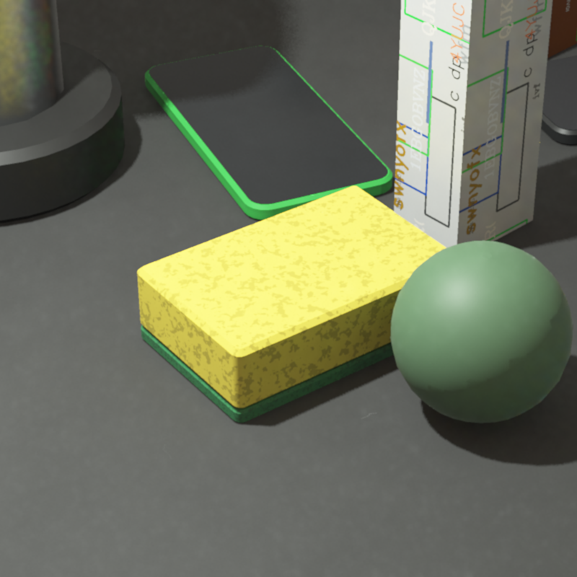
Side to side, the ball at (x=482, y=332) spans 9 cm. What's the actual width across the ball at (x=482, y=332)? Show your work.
Physical size = 9.0 cm (from the question)
No estimate is needed, so the answer is 9.0 cm.
